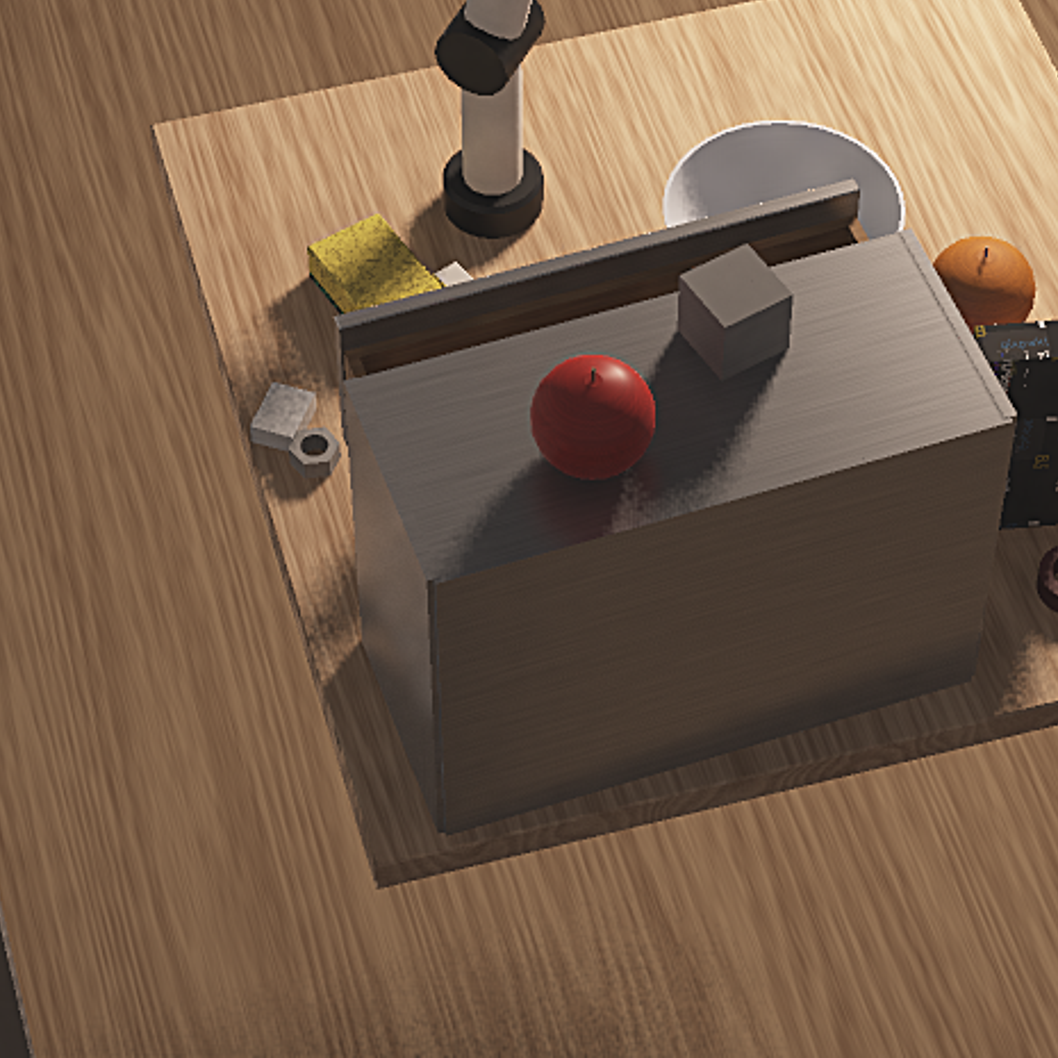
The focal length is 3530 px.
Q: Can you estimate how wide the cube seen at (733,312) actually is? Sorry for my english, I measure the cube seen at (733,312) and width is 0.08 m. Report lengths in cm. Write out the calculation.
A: Real size ≈ 8.0 cm (given)
There's nothing to calculate: the width is 8.0 cm.
